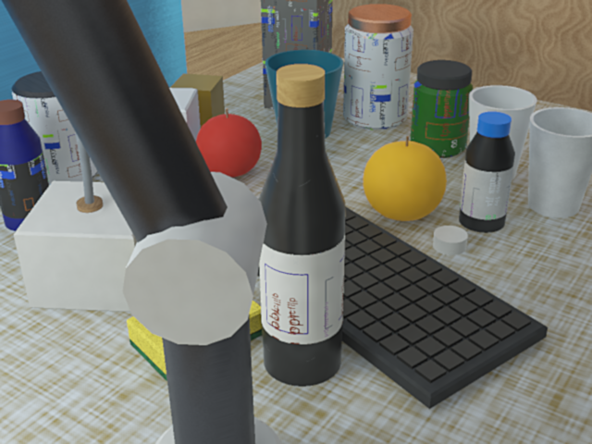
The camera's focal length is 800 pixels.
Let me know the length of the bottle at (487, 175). 4.5 inches
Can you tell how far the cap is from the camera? 28.9 inches
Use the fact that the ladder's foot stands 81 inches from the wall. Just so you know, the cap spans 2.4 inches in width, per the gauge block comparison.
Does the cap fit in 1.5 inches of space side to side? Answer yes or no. No
